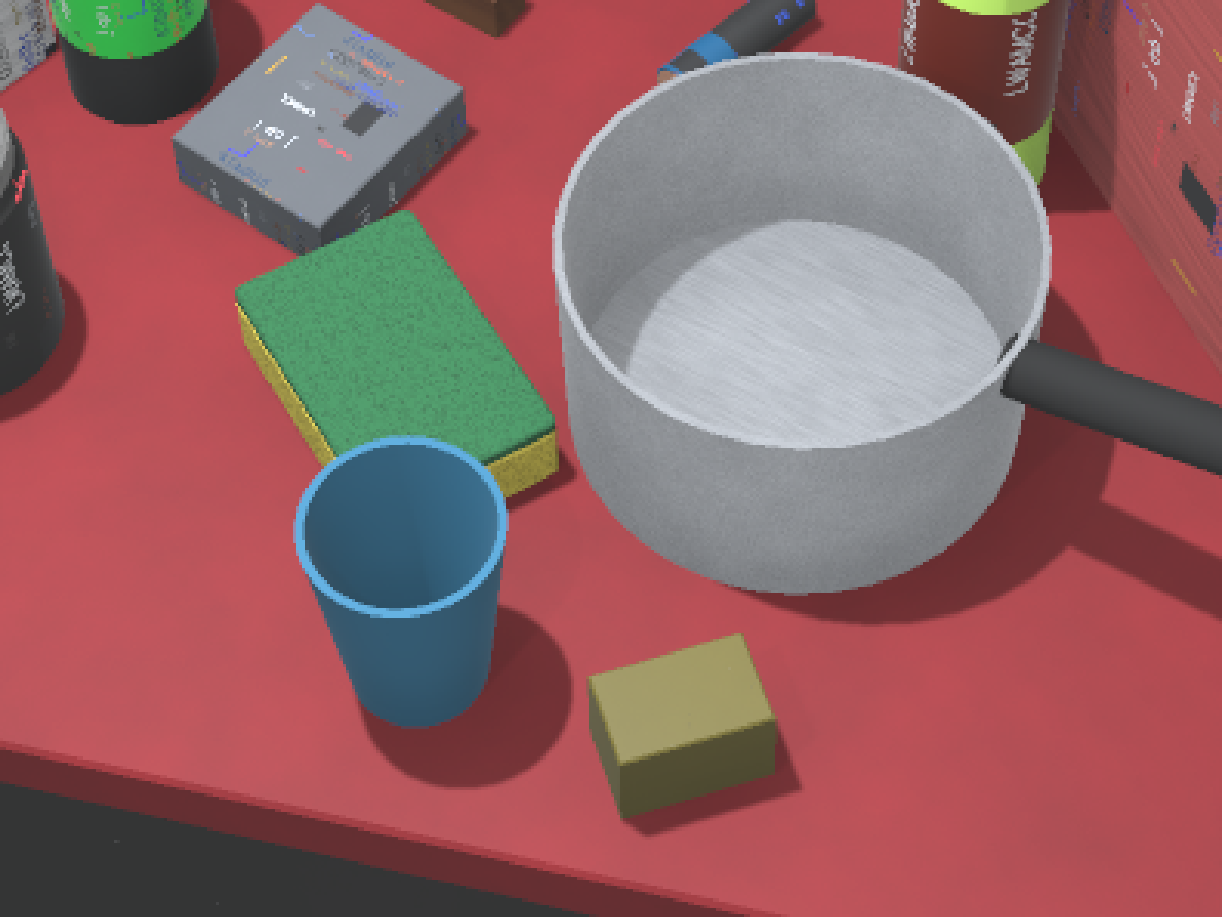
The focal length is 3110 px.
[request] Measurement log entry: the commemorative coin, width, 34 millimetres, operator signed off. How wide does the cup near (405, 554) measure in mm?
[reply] Something like 66 millimetres.
